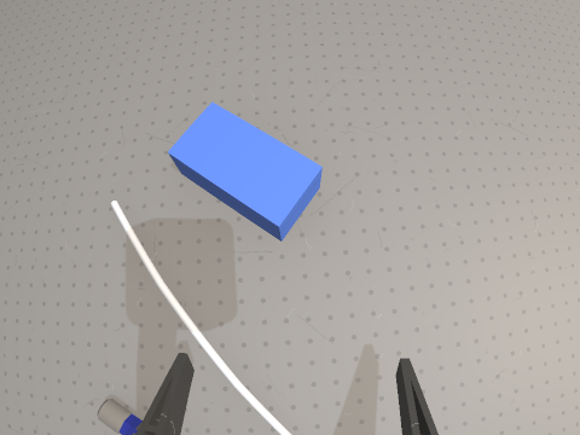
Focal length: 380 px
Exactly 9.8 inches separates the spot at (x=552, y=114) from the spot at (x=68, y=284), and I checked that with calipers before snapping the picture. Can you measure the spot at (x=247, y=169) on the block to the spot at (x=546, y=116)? ~6.1 inches
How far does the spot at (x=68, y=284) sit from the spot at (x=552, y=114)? 9.8 inches
